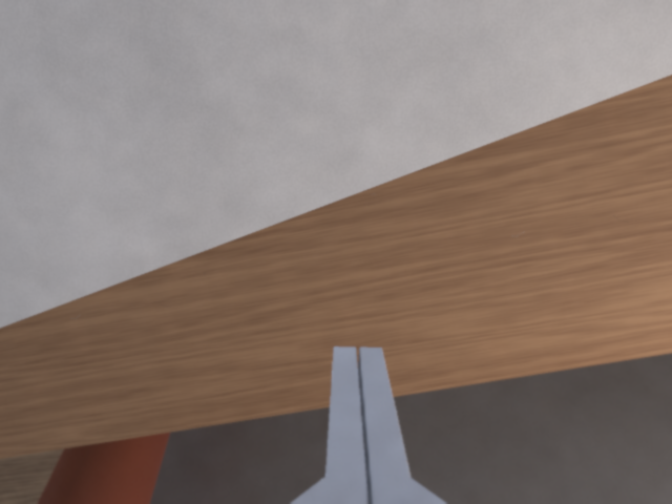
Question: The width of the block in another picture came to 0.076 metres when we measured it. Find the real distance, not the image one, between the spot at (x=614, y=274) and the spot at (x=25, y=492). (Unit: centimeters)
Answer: 157.6 cm

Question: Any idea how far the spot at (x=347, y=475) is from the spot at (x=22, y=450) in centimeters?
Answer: 25.5 cm

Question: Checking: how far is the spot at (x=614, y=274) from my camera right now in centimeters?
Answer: 22 cm

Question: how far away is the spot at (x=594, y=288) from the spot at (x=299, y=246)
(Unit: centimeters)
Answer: 13.1 cm

